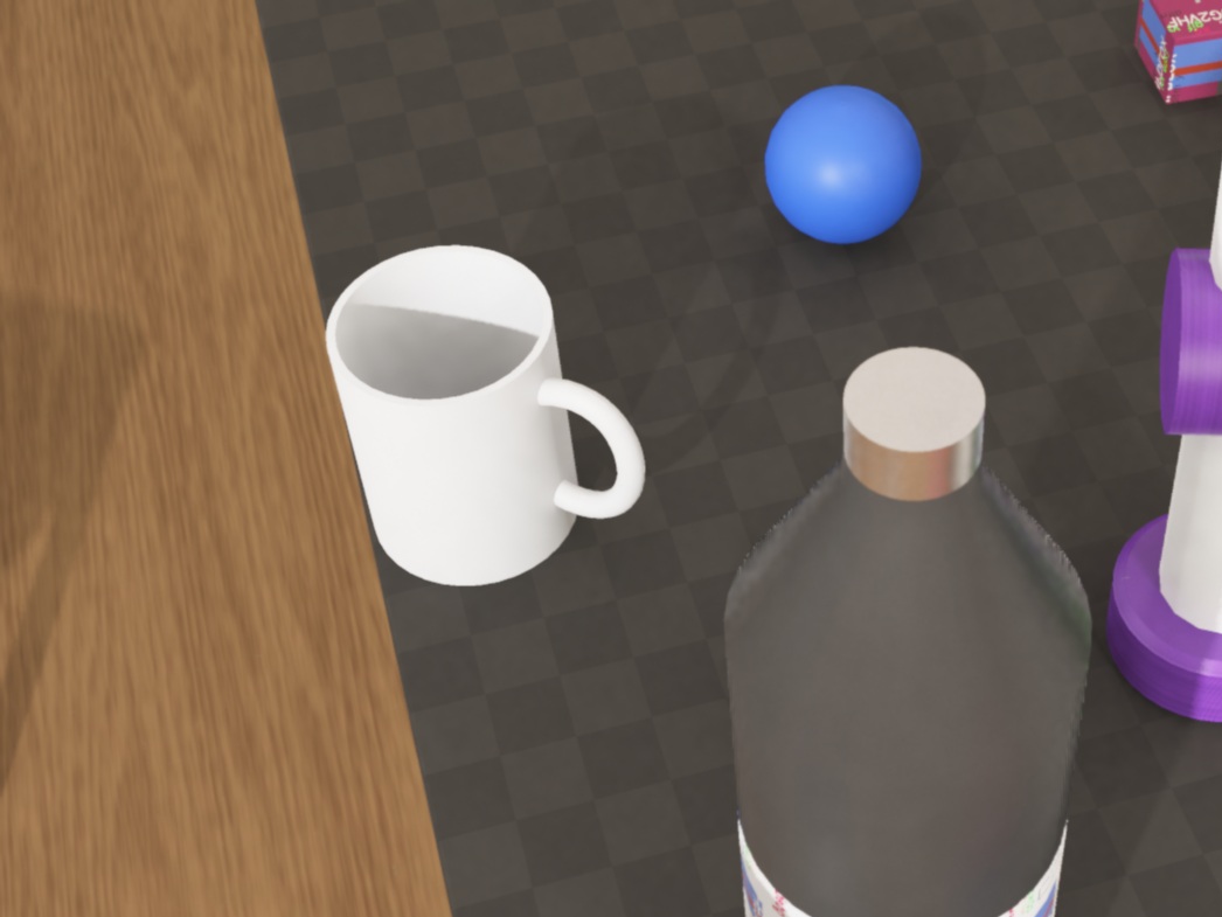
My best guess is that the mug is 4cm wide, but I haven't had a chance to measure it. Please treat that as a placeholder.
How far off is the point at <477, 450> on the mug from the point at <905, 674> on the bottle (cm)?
32.2cm

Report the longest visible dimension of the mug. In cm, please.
12.6cm

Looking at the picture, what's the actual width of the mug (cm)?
8.6cm

